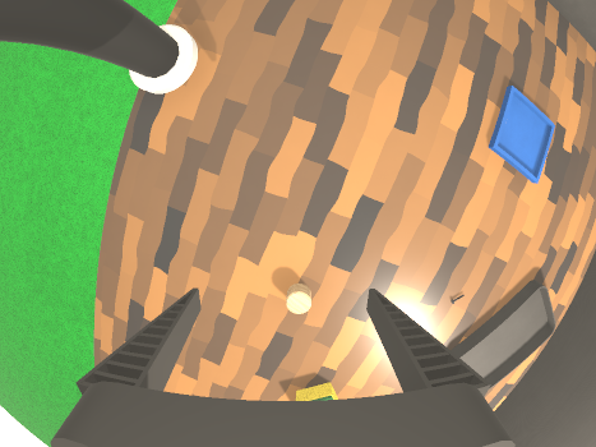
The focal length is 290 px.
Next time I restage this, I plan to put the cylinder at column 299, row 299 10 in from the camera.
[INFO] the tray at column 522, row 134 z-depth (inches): 11.6
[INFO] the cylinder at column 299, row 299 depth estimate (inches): 12.8
